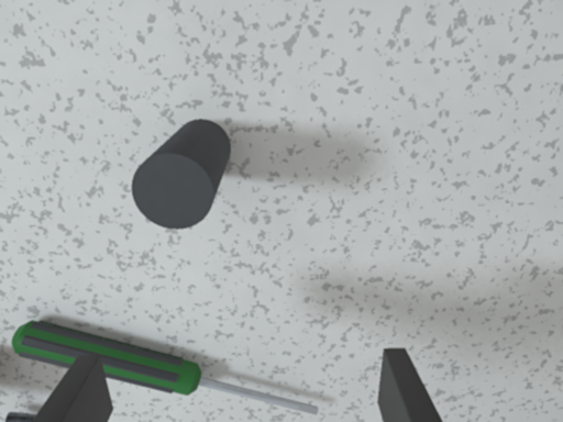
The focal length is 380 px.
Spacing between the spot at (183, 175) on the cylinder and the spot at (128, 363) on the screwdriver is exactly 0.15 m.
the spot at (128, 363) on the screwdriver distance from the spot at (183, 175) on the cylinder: 0.15 m
